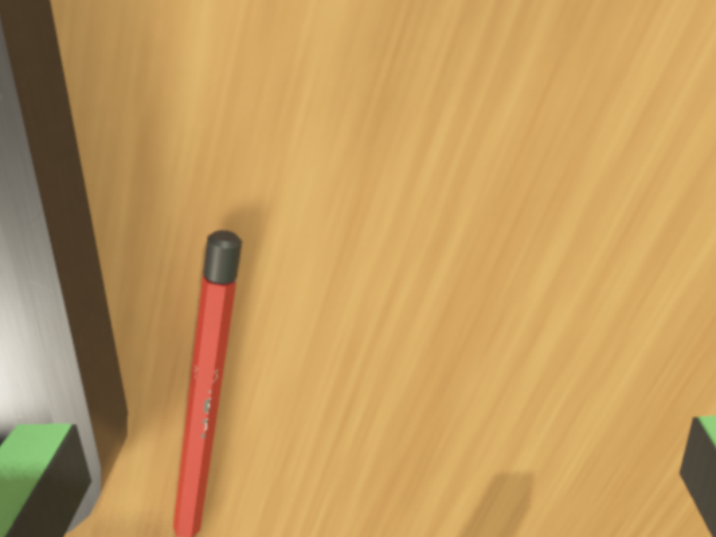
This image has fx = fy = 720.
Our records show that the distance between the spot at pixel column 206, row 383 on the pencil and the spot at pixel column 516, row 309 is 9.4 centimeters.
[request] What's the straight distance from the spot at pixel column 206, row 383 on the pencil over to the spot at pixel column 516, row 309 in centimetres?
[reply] 9.4 centimeters
